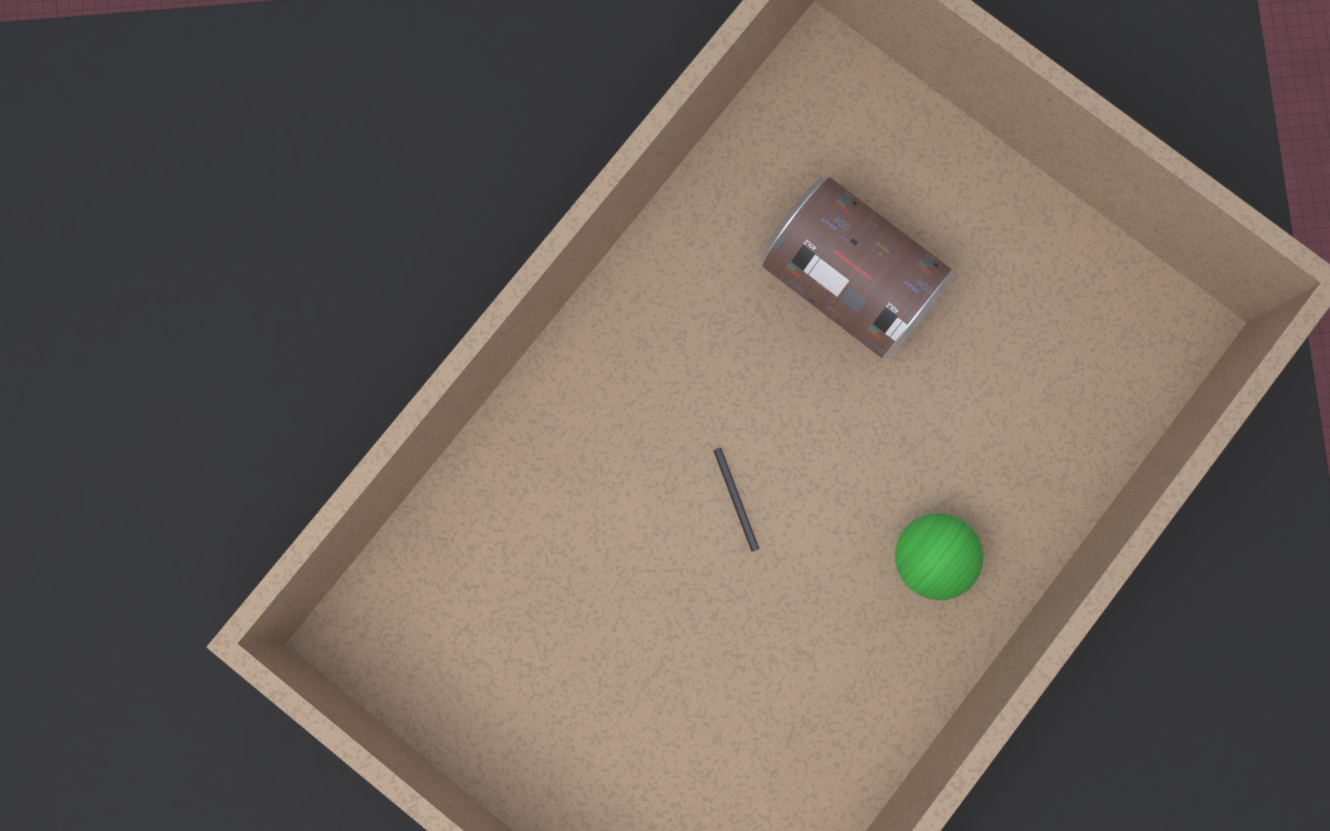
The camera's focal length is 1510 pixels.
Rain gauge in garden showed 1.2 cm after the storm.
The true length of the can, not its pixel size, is 11 cm.
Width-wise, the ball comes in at 5 cm.
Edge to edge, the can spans 7 cm.
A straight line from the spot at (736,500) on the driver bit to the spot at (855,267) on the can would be 17 cm long.
